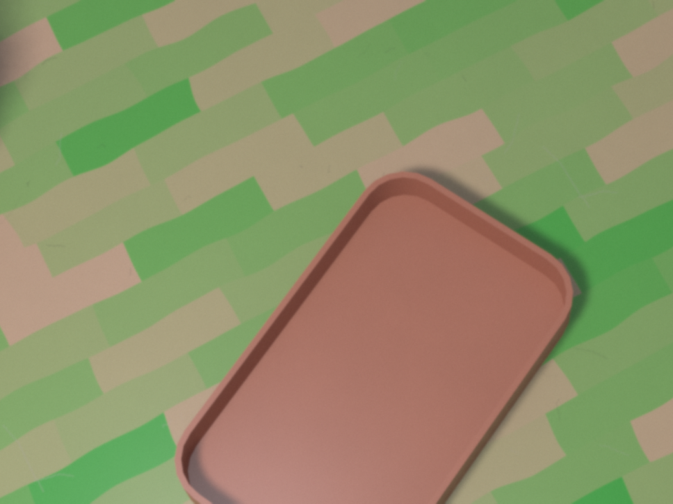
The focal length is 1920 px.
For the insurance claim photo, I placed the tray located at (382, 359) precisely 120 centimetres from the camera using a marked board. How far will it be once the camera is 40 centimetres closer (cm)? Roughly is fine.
80 centimetres.
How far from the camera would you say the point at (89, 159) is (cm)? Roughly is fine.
126 centimetres.
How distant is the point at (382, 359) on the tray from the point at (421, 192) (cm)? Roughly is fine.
11 centimetres.
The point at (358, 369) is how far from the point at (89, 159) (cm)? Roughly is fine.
23 centimetres.
